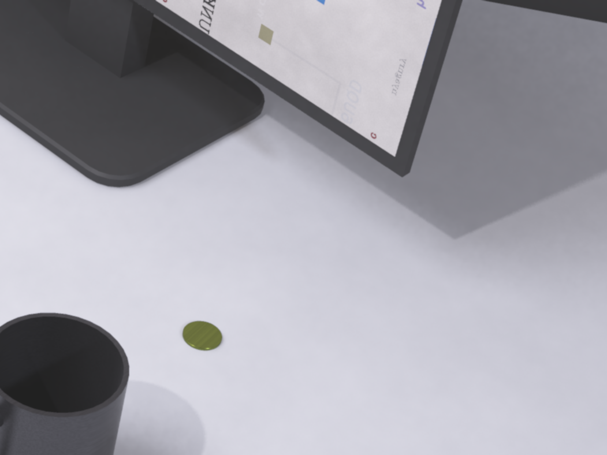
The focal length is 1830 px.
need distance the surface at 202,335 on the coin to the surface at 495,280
roughly 8.5 in
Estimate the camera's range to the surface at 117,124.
I'd estimate 48.9 in.
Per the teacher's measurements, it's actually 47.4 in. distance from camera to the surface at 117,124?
You said it's 47.4 in.
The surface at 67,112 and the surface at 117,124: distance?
I get 1.3 in.
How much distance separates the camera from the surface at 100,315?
That's 42.3 in.
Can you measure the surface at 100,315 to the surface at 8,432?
I get 7.1 in.
